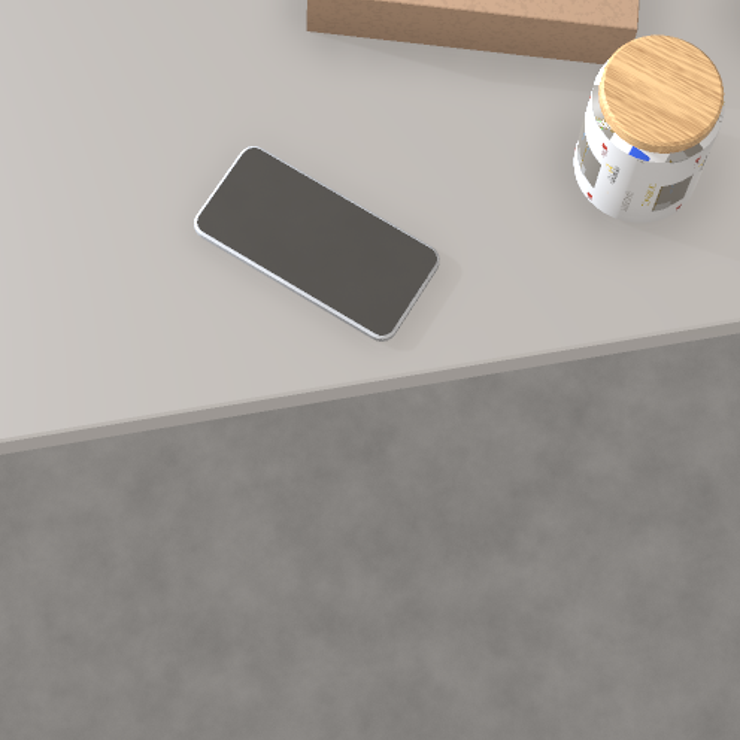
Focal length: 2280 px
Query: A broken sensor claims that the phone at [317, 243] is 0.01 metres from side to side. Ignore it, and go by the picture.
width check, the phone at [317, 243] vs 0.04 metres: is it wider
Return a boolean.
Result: true
